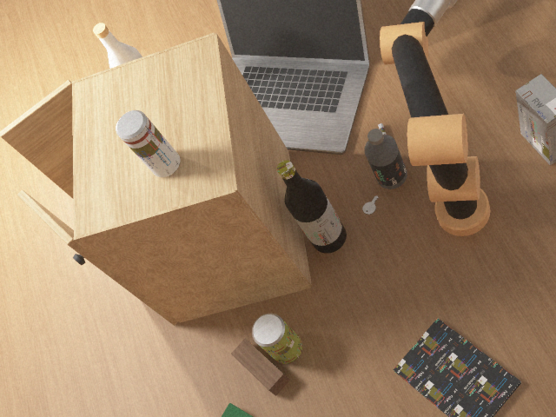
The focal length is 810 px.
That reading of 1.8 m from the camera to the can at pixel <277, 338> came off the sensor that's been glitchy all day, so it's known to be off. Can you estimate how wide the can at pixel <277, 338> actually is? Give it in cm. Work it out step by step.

Distance from the camera ~ 151.9 cm
Opposite edges: (265, 350), (289, 327)
Size in pixels = sqrt((289 - 265)**2 + (350 - 327)**2) = 33 px
Actual size = distance from the camera * size in pixels / focal length = 151.9 * 33 / 810 = 6.2 cm
